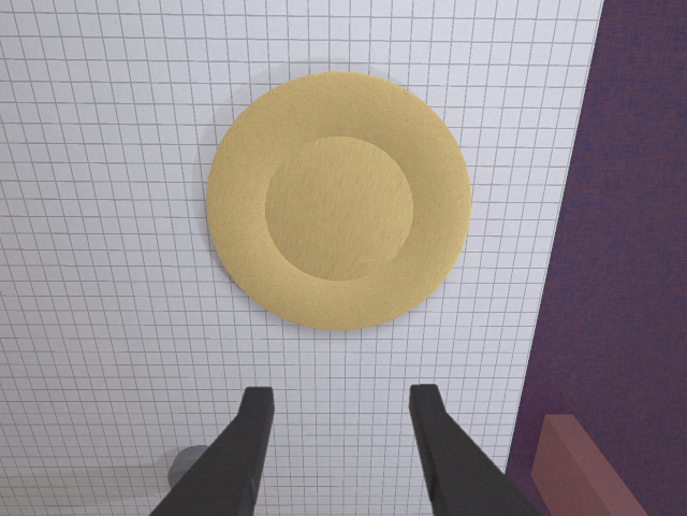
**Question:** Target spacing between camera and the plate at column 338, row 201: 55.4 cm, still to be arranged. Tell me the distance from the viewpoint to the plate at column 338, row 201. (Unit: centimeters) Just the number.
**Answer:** 40.9

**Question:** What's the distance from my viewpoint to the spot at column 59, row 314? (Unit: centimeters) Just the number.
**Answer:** 45.8

